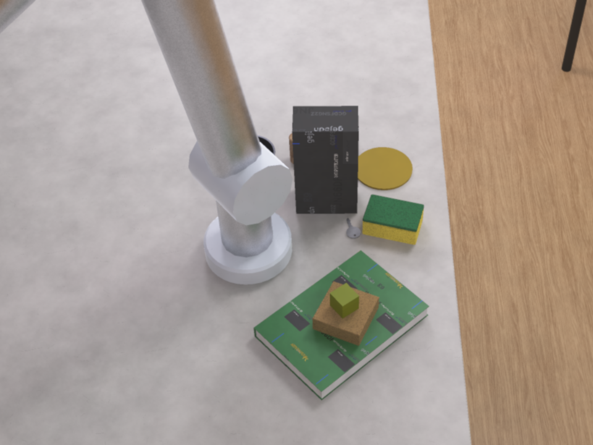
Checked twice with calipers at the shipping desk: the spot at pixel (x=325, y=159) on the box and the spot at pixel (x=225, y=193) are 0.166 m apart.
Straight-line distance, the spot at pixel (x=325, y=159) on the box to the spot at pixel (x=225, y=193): 0.166 m.
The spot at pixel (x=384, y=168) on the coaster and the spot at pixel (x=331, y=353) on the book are 0.319 m apart.
